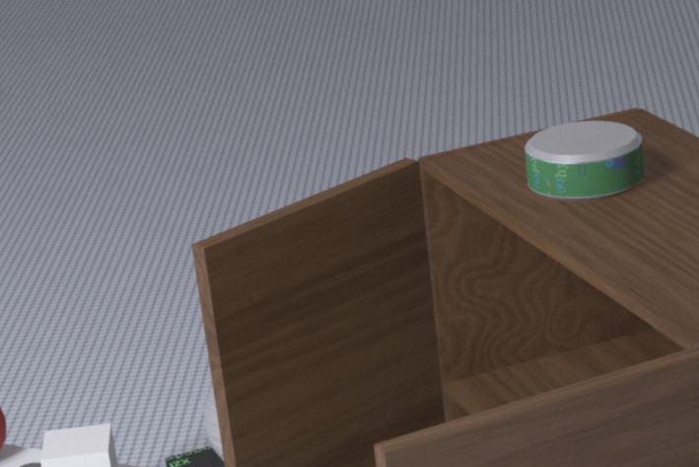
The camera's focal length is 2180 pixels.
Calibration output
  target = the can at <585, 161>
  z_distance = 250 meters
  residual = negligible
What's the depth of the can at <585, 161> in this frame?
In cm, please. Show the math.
250 meters can't be right, so I'll go by the picture.
Real size ≈ 8.2 cm
Edges: (527, 164), (642, 158)
Apparent size = √((642 − 527)² + (164 − 158)²) = 115 px
Distance from the camera = focal length × real size ÷ apparent size = 2180 × 8.2 ÷ 115 = 155.4 cm
